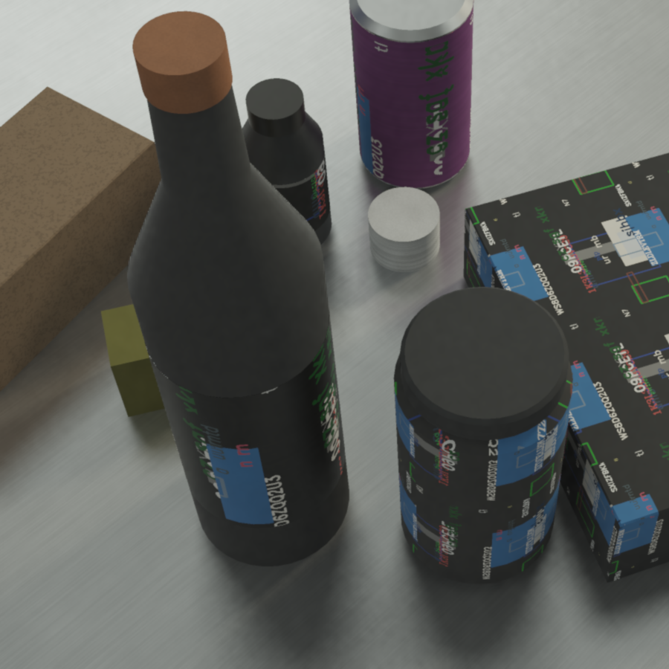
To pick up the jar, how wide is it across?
2.8 inches.

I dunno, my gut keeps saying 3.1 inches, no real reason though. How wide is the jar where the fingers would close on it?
2.8 inches.

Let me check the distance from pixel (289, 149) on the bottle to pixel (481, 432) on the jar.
9.3 inches.

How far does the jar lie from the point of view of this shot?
21.4 inches.

